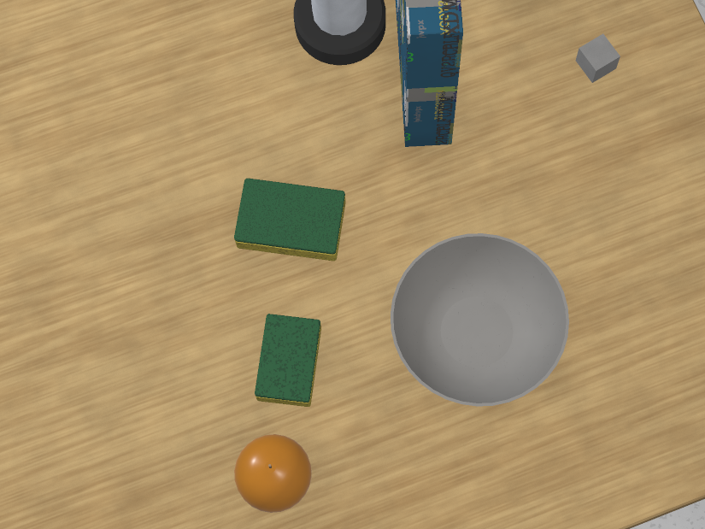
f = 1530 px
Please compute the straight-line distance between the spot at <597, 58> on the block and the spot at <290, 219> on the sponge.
0.37 meters
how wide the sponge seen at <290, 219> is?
0.07 meters
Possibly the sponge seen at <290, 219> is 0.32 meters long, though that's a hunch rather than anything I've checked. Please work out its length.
0.11 meters
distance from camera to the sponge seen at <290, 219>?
1.59 meters
